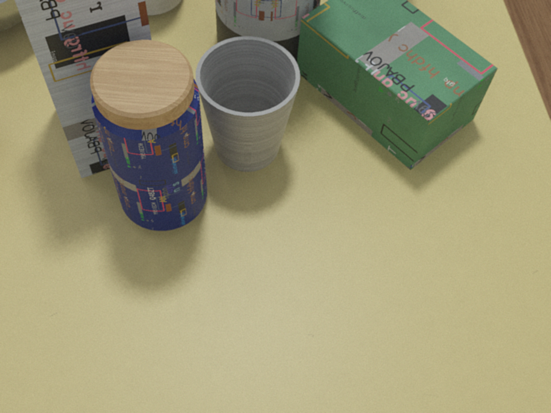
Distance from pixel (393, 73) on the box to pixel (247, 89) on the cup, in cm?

11.2 cm

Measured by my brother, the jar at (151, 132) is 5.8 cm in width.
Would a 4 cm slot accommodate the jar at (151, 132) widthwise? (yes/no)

no

